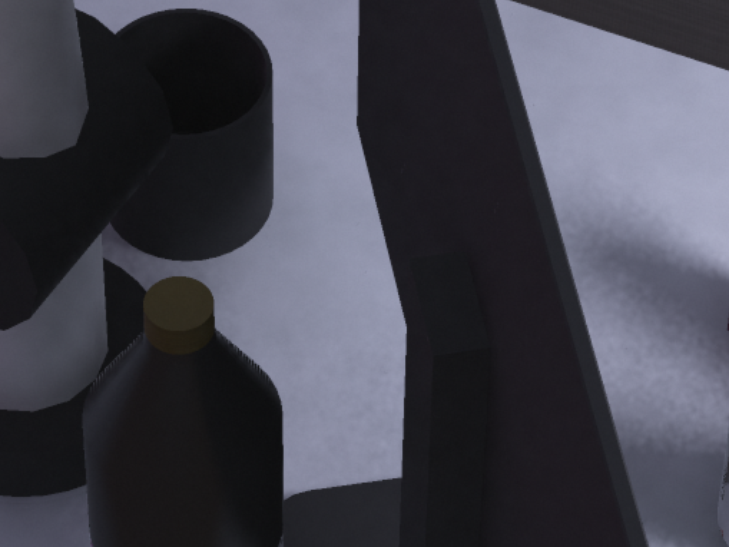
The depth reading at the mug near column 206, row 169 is 2.12 metres.
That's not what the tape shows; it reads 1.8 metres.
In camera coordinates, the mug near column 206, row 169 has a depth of 1.8 metres.
